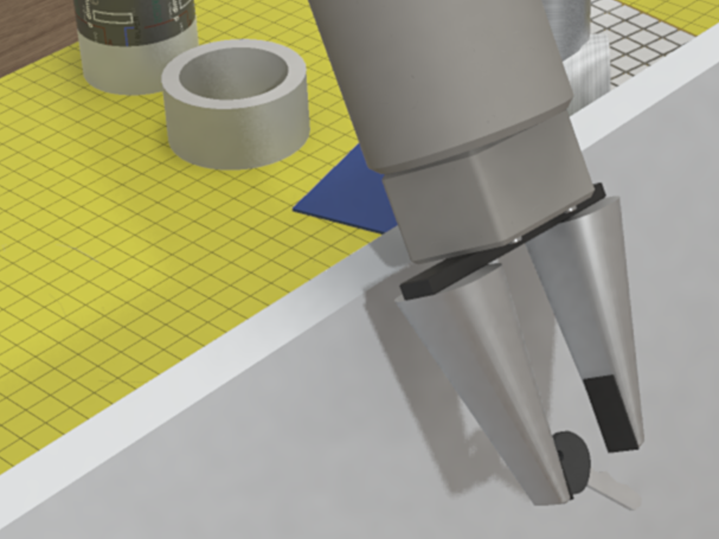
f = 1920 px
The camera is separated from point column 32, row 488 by 596 mm.
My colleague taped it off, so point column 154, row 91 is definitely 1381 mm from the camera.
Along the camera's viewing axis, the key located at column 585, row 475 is 658 mm out.
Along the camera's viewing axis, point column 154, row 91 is 1381 mm out.
